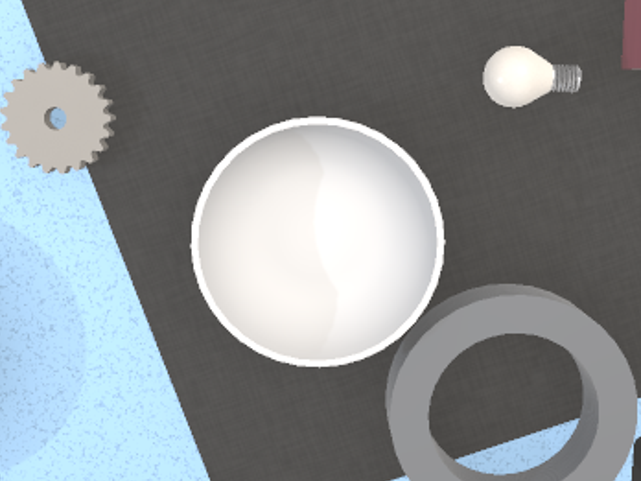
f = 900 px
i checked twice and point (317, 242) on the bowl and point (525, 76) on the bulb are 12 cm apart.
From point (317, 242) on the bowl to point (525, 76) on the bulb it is 12 cm.
